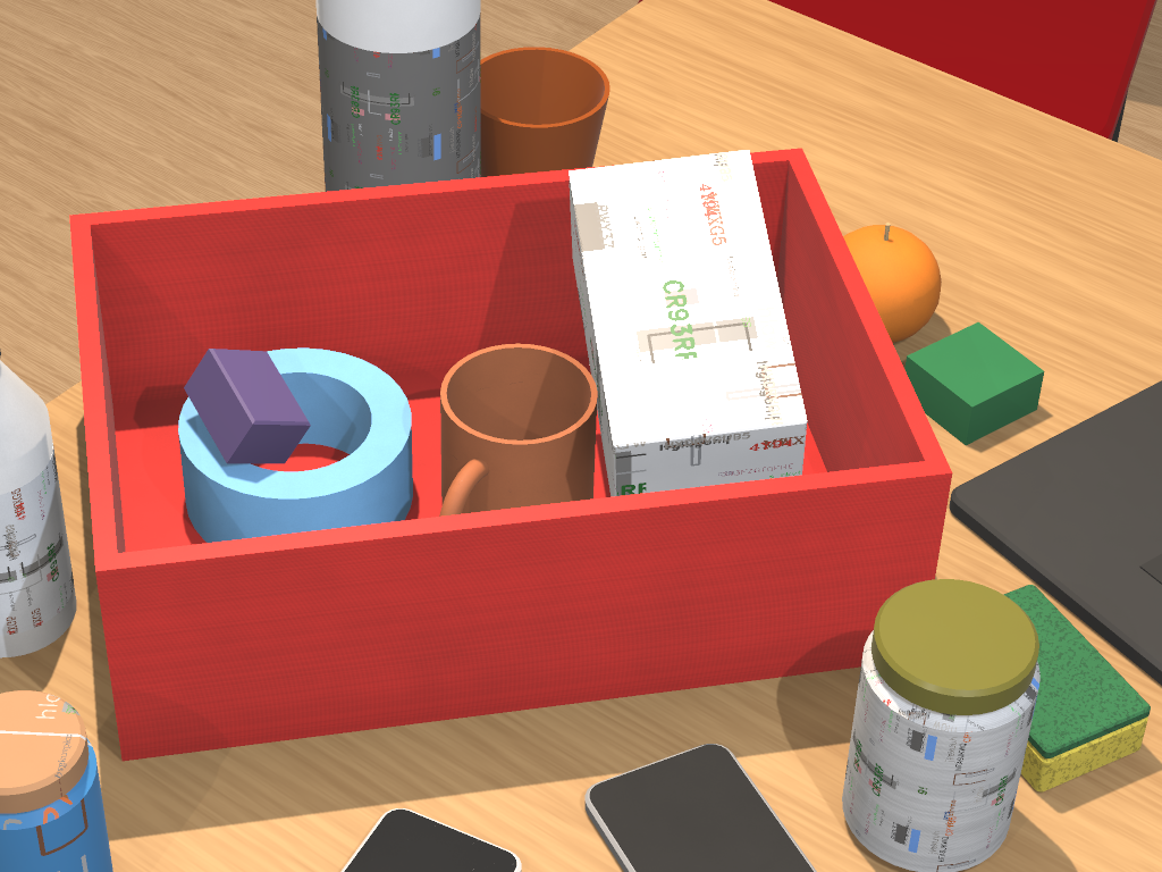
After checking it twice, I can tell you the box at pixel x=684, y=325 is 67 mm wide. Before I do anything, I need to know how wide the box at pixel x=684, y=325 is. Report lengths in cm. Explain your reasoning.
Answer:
Real size = 6.7 cm (from the question)
Answer: 6.7 cm
